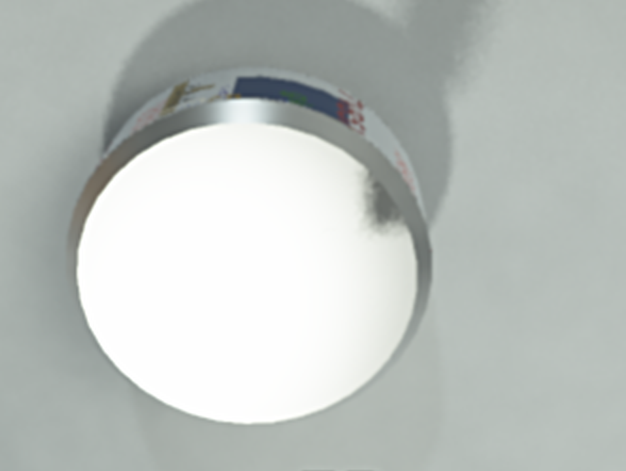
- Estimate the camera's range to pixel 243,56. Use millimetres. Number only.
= 230
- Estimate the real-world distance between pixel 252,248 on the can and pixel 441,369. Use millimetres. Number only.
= 83
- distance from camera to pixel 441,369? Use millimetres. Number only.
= 269
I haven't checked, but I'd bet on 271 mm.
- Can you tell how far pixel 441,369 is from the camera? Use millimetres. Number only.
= 269
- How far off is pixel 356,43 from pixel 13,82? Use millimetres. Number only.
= 85
